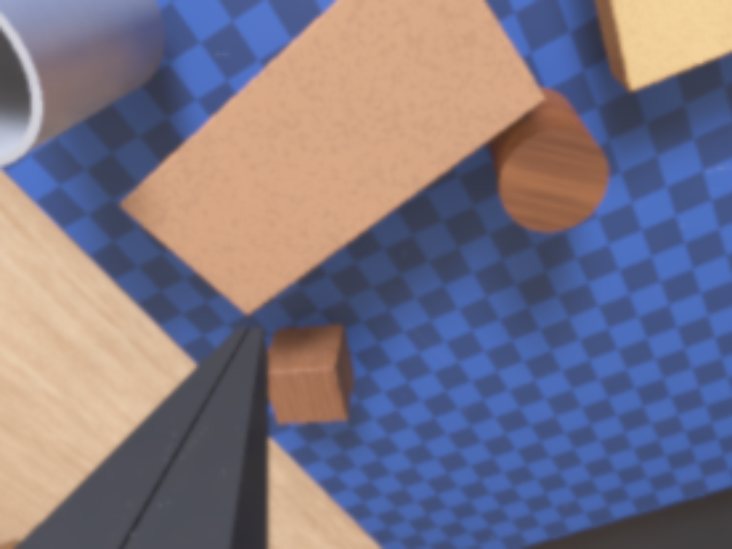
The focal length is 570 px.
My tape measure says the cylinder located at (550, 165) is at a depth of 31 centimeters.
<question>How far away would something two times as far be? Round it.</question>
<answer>62 centimeters.</answer>
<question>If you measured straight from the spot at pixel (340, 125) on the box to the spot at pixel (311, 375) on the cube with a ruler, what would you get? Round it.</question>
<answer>21 centimeters.</answer>
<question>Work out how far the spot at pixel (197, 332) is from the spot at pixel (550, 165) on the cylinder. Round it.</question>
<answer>34 centimeters.</answer>
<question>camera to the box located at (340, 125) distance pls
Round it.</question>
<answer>32 centimeters.</answer>
